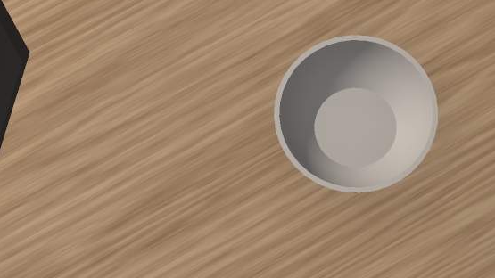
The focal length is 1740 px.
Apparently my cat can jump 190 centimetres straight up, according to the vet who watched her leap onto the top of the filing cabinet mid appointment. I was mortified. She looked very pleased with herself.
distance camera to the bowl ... 100 centimetres.
